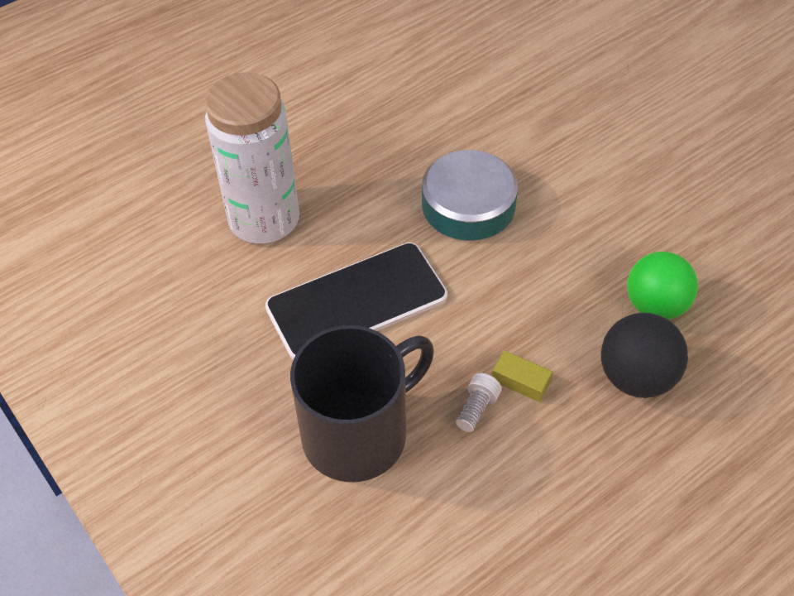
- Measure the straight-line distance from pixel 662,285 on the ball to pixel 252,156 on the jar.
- 0.344 metres
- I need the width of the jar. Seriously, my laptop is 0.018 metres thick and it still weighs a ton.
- 0.063 metres
